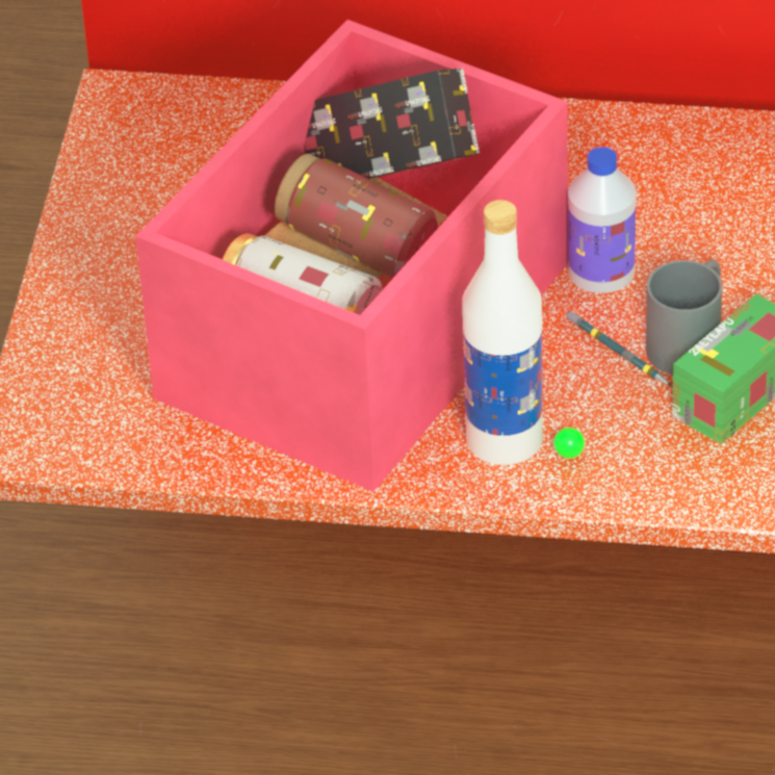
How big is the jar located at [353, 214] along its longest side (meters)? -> 0.16 metres
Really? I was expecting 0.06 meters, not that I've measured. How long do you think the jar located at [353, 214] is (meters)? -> 0.16 metres
